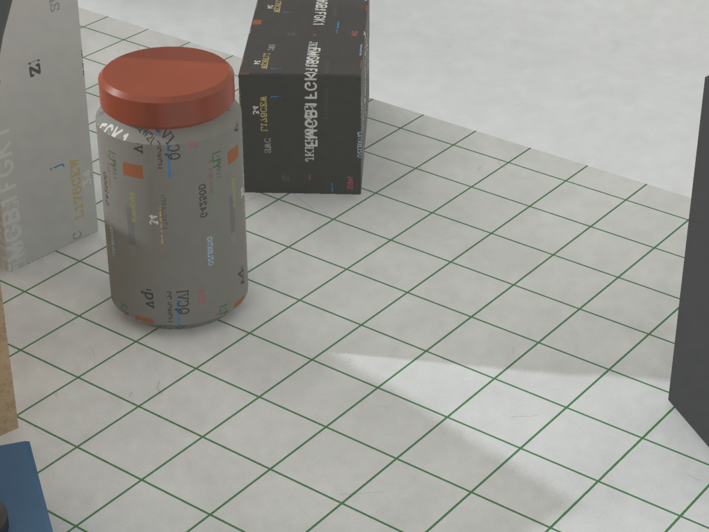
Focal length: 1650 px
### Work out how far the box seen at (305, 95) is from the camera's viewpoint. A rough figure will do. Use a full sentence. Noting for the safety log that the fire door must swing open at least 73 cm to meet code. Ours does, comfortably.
The z-distance from the camera to the box seen at (305, 95) is 83 cm.

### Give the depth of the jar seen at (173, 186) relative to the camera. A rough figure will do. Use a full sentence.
The jar seen at (173, 186) has a depth from the camera of 70 cm.

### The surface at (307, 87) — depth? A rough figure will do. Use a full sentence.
The depth at the surface at (307, 87) is 83 cm.

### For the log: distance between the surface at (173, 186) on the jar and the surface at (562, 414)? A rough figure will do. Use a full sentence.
The straight-line distance between the surface at (173, 186) on the jar and the surface at (562, 414) is 19 cm.

